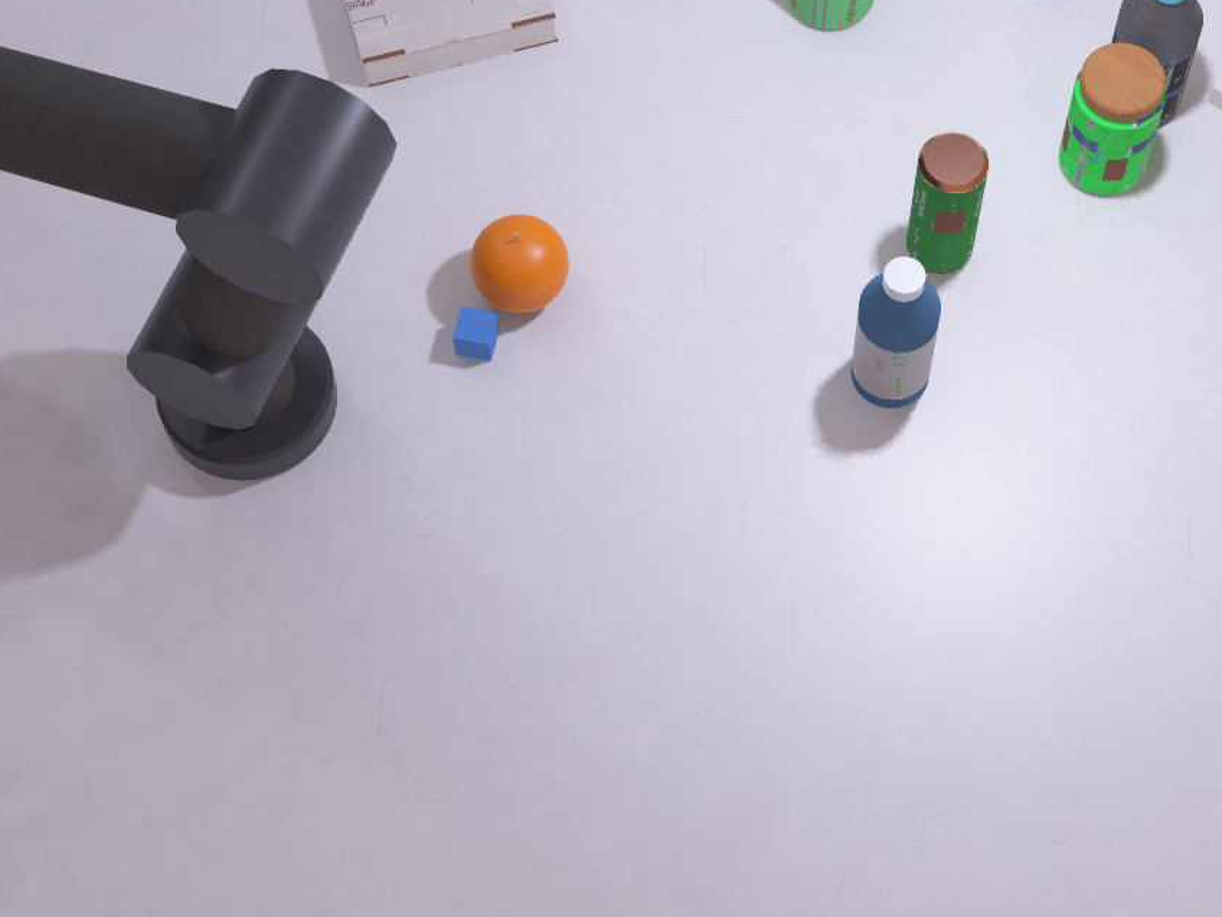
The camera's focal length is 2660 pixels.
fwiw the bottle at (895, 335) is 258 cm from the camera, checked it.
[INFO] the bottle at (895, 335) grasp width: 8 cm.
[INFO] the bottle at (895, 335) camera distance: 258 cm.
